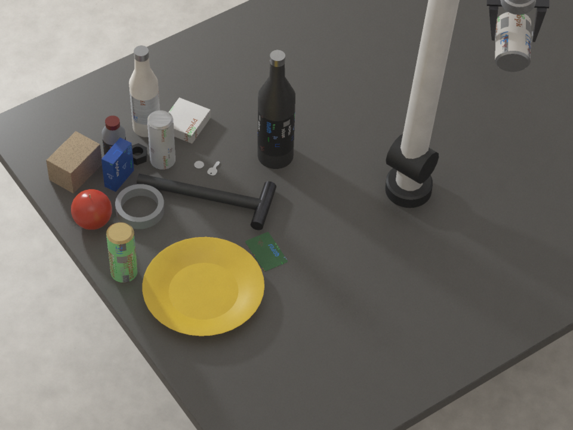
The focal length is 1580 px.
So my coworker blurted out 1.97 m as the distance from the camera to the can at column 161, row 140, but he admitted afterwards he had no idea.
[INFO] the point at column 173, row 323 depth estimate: 3.05 m
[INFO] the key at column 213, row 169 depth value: 3.31 m
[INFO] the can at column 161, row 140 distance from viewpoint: 3.24 m
